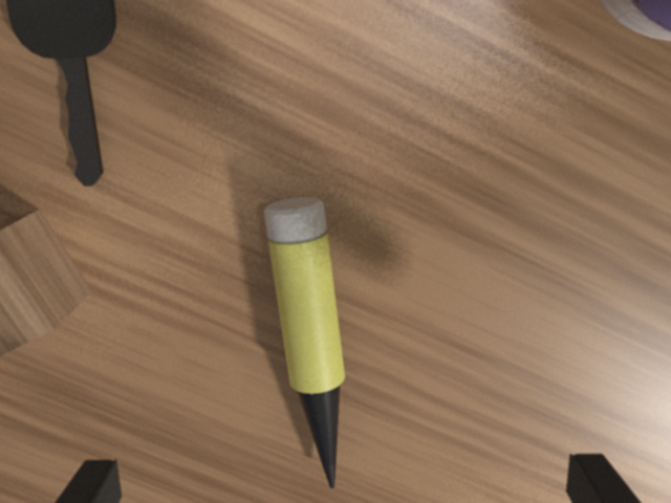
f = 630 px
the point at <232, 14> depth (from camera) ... 155 mm
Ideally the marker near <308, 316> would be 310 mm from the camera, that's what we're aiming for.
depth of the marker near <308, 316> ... 163 mm
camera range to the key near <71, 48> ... 154 mm
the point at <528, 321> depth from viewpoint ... 181 mm
